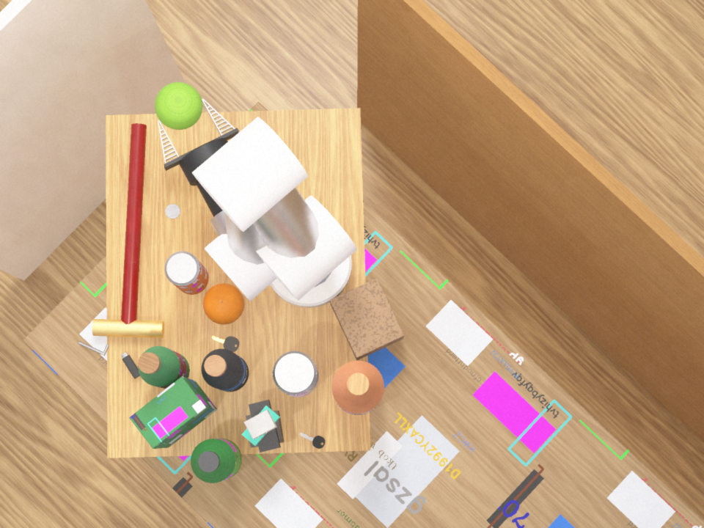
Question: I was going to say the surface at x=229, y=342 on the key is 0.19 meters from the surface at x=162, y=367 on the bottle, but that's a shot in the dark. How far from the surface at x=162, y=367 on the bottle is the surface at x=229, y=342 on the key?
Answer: about 0.21 meters

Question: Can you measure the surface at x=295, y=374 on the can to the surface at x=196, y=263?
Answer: about 0.22 meters

